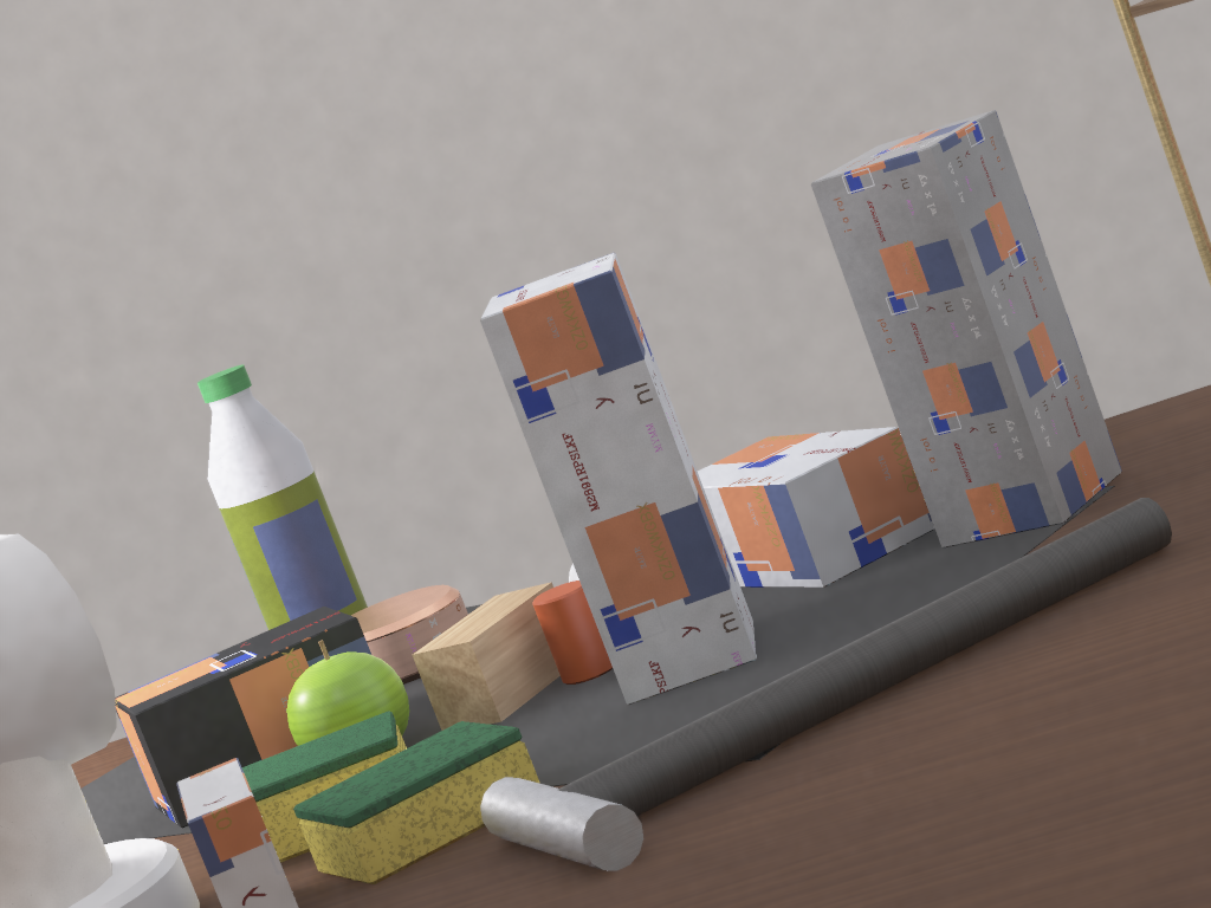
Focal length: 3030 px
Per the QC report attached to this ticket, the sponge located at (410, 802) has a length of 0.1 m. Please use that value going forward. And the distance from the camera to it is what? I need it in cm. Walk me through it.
Actual span = 10.0 cm (given)
Edges: (312, 856), (525, 747)
Span in the image = sqrt((525 - 312)**2 + (856 - 747)**2) = 239 px
Distance from the camera = focal length * actual span / span in the image = 3030 * 10.0 / 239 = 126.8 cm
